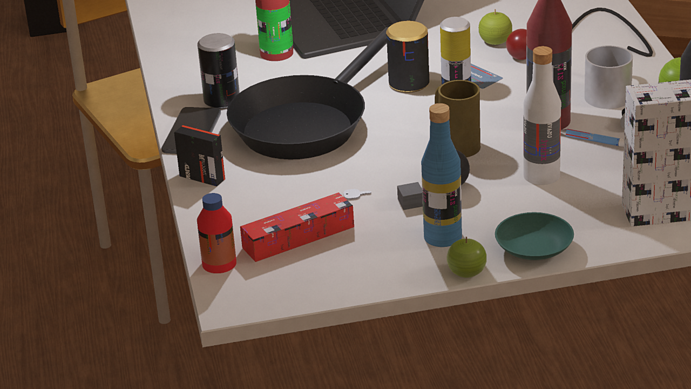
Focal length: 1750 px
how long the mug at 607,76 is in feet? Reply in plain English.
The overall length of the mug at 607,76 works out to 0.4 ft.
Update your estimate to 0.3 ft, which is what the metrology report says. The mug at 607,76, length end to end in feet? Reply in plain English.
The overall length of the mug at 607,76 works out to 0.3 ft.
